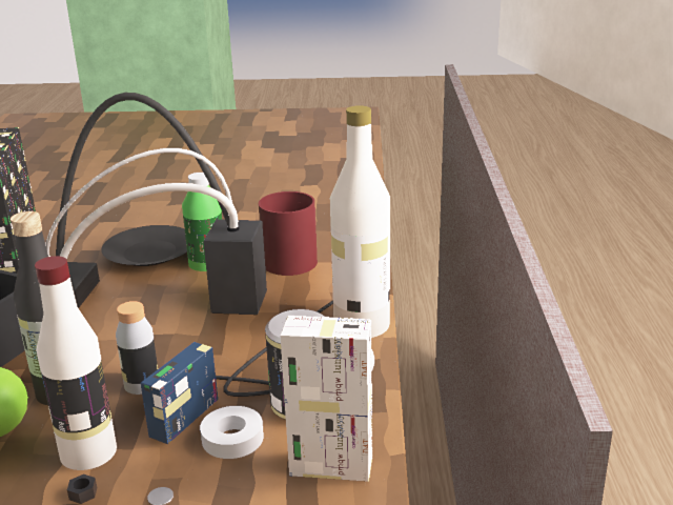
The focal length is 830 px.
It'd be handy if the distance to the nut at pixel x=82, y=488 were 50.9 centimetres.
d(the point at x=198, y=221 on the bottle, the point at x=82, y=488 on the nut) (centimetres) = 49.3
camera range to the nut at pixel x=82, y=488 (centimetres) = 85
